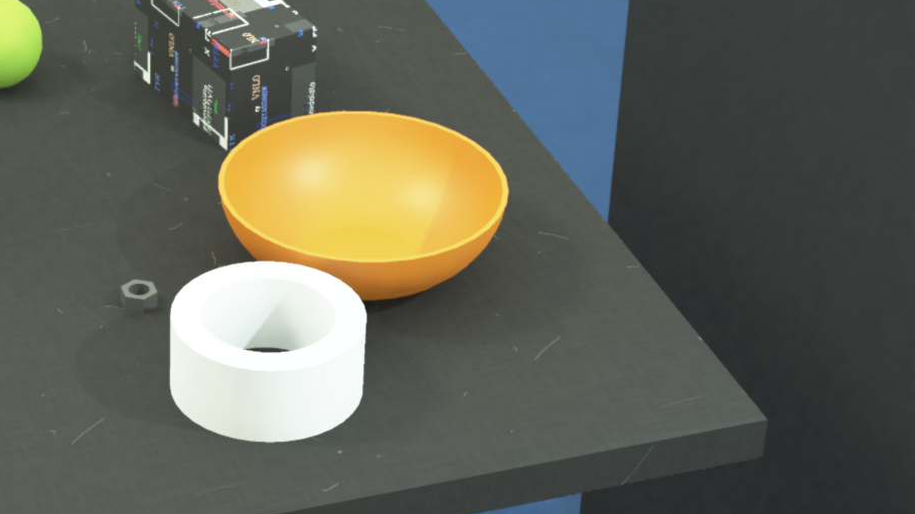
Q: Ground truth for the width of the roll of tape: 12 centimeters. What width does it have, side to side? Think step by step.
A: Real size ≈ 12.0 cm (as stated)
There's nothing to calculate: the width is 12.0 cm.
